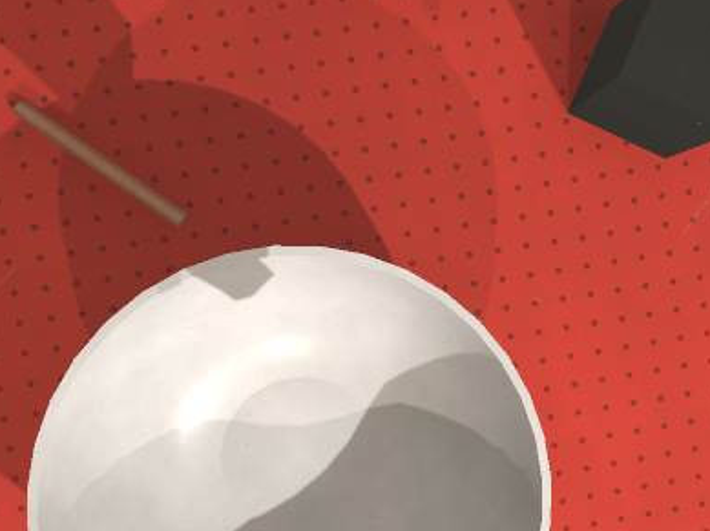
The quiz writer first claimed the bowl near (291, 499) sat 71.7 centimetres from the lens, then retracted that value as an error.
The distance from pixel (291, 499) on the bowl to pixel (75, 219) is 14.3 centimetres.
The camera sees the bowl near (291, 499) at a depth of 25.9 centimetres.
